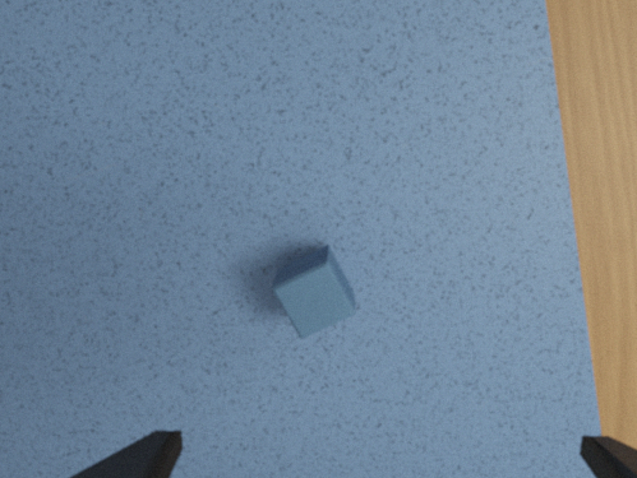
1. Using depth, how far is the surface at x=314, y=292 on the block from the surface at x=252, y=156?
71 mm
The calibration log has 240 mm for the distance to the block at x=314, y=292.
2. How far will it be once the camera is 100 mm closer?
140 mm
